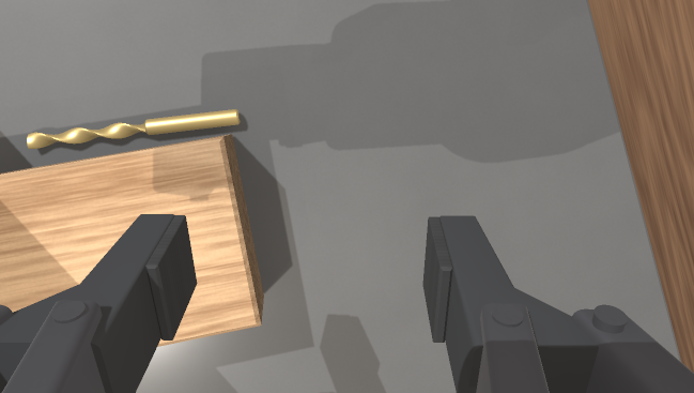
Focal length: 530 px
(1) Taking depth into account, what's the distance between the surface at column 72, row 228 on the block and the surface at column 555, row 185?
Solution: 0.165 m
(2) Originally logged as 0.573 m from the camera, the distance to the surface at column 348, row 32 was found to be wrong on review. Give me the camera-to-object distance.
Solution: 0.183 m
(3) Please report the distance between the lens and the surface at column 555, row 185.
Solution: 0.201 m
